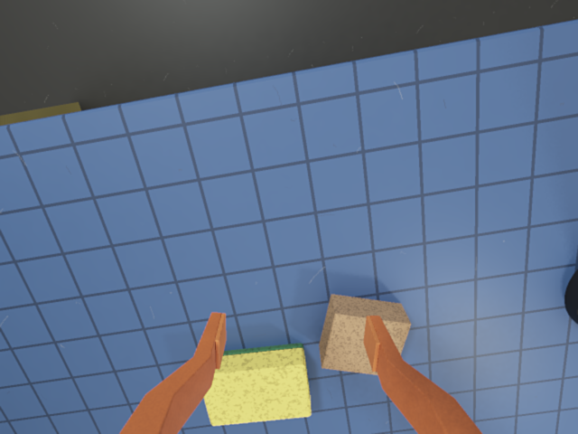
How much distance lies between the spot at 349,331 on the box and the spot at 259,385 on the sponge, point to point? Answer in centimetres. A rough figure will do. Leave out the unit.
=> 10
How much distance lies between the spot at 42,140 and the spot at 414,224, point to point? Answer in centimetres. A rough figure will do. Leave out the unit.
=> 30
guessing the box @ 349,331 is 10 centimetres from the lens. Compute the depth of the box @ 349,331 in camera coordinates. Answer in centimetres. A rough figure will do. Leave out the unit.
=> 32
